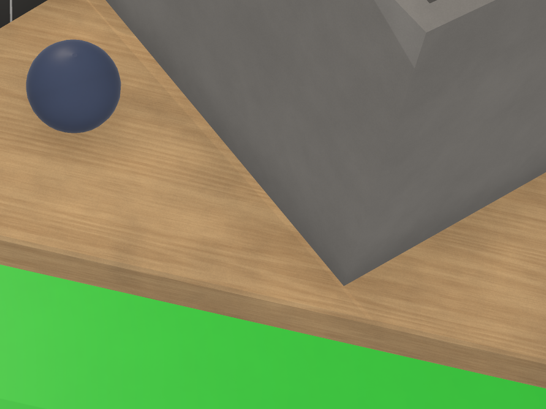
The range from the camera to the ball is 0.812 m.
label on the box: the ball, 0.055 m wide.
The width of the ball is 0.055 m.
